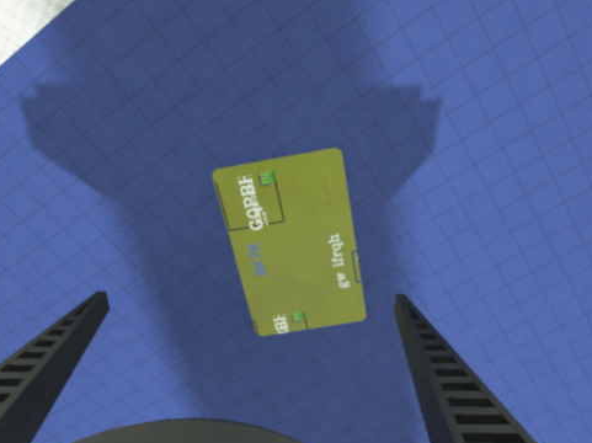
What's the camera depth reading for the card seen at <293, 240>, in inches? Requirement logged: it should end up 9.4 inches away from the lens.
7.8 inches.
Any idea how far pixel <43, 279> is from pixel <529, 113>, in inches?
8.7 inches.
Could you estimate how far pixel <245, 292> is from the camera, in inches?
8.2 inches.
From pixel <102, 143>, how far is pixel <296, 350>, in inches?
5.1 inches.
